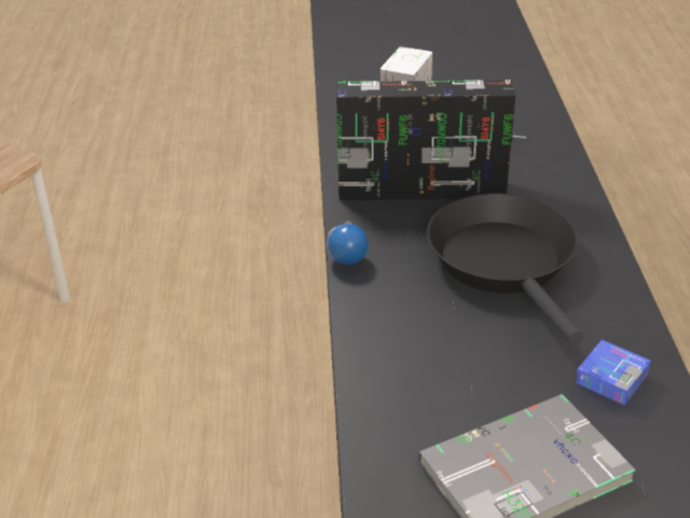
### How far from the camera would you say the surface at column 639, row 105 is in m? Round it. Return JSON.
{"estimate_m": 3.7}

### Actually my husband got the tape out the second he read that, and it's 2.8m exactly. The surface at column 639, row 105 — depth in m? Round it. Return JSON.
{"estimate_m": 2.8}

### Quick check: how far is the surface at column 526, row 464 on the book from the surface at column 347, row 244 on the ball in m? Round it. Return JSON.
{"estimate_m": 0.4}

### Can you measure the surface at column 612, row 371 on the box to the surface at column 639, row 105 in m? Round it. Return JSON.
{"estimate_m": 1.9}

